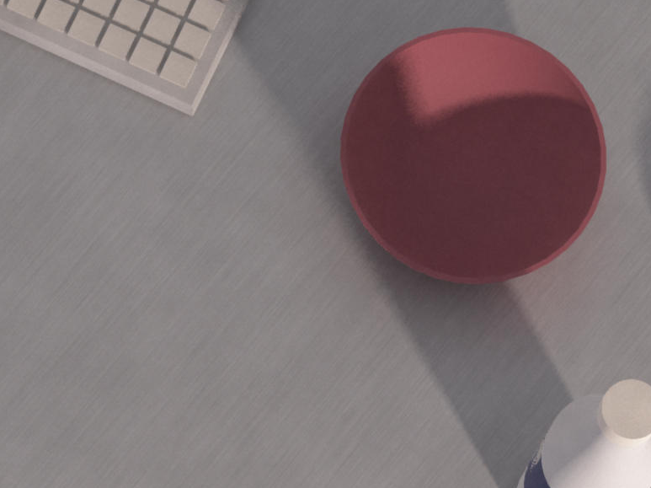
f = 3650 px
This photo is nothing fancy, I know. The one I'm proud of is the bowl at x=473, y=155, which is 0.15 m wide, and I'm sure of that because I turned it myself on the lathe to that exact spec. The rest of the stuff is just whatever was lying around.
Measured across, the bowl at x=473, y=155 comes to 0.15 m.
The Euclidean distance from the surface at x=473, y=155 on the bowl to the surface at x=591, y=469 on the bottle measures 0.28 m.
